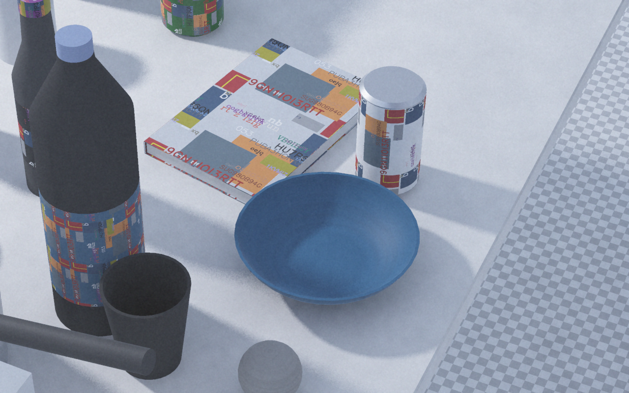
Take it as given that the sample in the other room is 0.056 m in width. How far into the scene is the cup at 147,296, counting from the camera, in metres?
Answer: 1.4
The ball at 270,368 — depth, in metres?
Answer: 1.33
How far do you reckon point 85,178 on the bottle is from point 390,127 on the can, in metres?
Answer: 0.35
